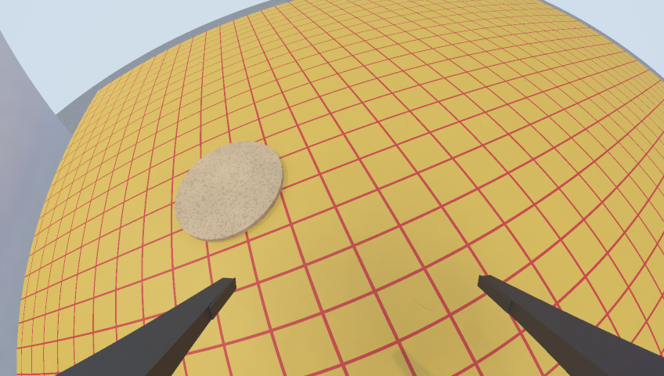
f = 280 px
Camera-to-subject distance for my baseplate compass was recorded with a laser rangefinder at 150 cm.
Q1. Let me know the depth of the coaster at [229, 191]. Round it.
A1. 22 cm

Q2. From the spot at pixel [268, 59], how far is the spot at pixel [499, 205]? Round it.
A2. 34 cm

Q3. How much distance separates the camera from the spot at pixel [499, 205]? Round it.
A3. 18 cm

